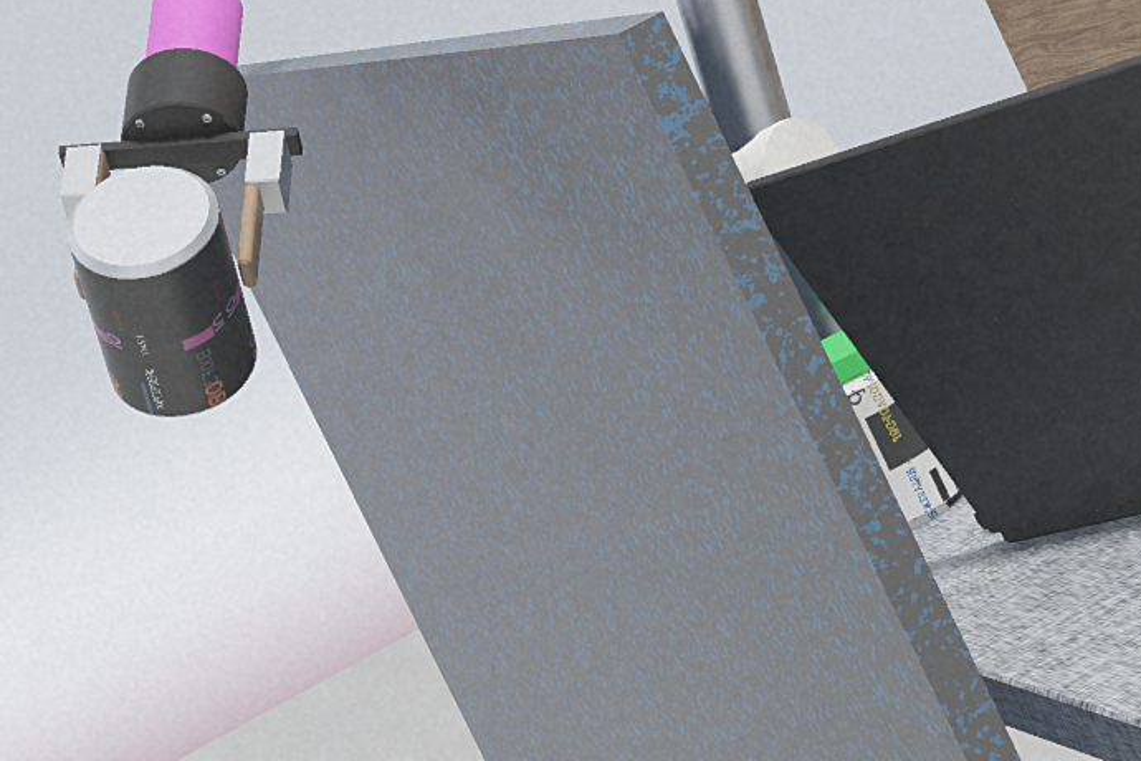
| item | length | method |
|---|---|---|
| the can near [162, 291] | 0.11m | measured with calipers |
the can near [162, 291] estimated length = 0.11m
